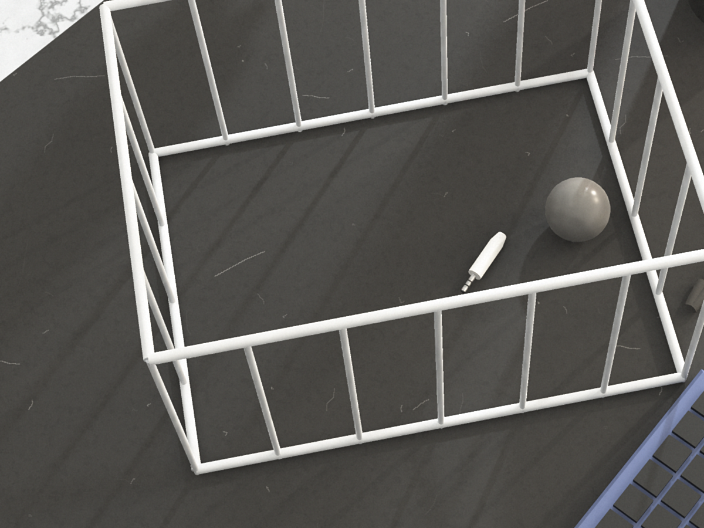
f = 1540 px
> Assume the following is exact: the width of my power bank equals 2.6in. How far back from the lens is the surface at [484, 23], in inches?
41.1in
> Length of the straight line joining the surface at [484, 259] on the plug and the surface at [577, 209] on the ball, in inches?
2.6in
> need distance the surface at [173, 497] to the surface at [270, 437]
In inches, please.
2.8in
